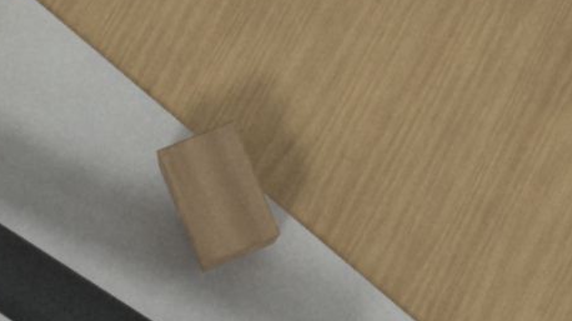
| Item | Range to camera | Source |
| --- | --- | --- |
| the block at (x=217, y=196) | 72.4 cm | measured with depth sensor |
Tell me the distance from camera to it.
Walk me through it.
Depth = 72.4 cm (given)
No estimate is needed, so the answer is 72.4 cm.
